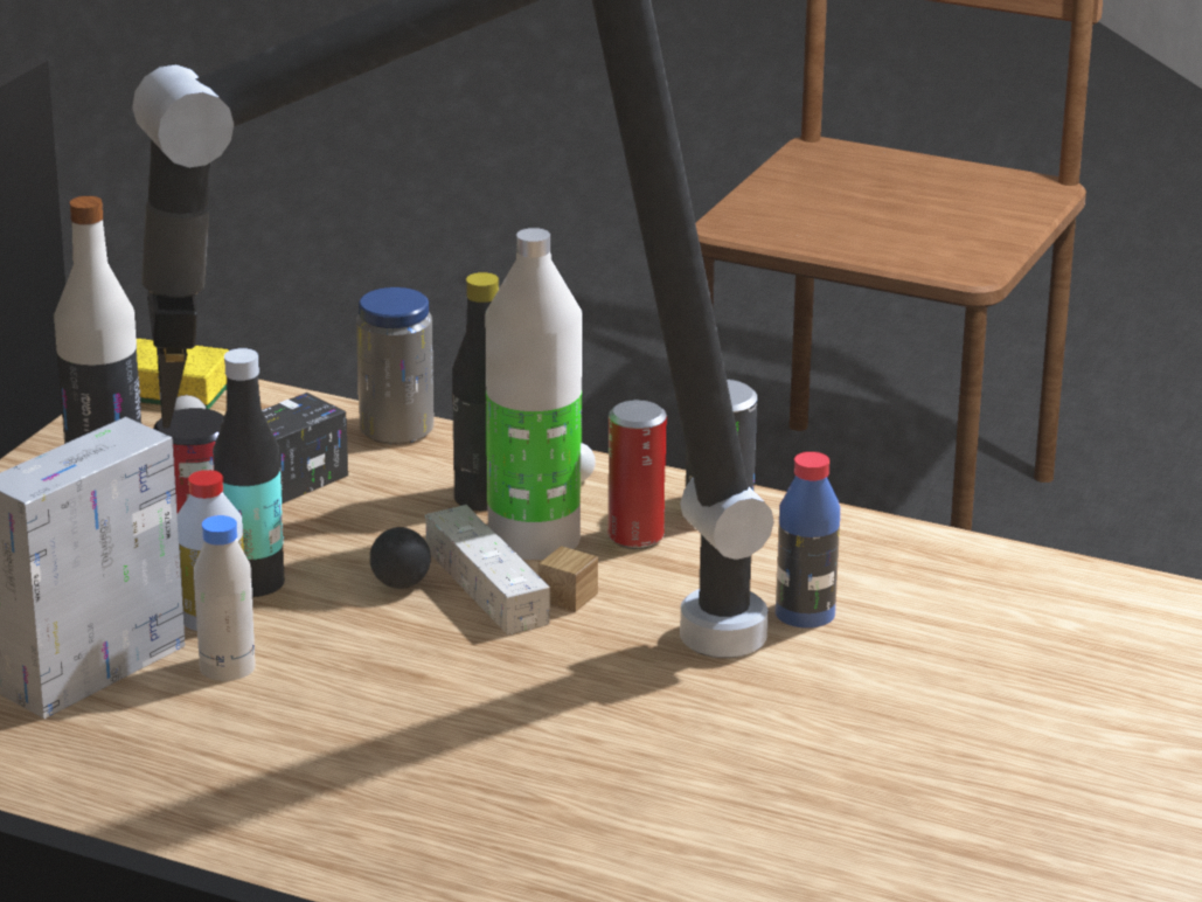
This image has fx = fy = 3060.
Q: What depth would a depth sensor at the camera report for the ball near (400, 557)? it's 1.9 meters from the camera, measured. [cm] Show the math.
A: Distance from the camera ~ 190.0 cm (given)
No estimate is needed, so the answer is 190.0 cm.
